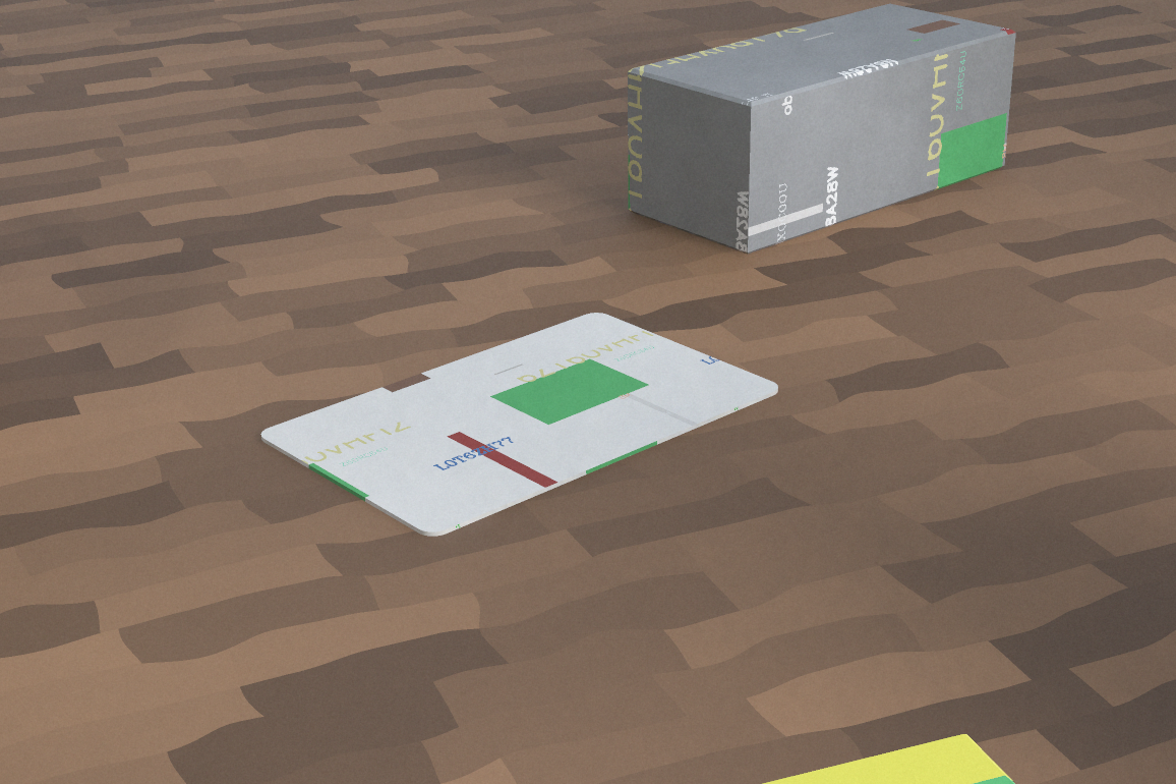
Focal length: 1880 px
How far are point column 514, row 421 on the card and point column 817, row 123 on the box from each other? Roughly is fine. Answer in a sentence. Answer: I'd say 12 cm.
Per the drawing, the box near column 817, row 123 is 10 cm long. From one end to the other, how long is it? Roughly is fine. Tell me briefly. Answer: Using the given value, 10 cm.
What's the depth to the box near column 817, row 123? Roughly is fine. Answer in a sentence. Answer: That's 42 cm.
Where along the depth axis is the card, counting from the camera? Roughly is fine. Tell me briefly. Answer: Depth: 35 cm.
